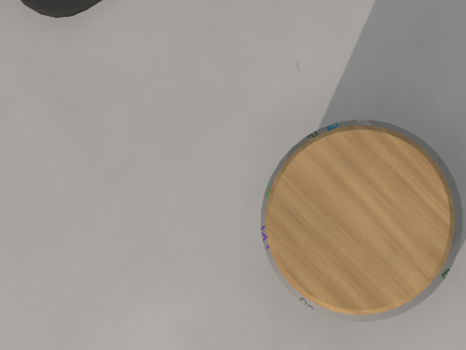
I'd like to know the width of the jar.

The jar measures 8.8 centimetres across.

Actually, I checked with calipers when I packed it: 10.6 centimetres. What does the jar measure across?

The jar measures 10.6 centimetres across.

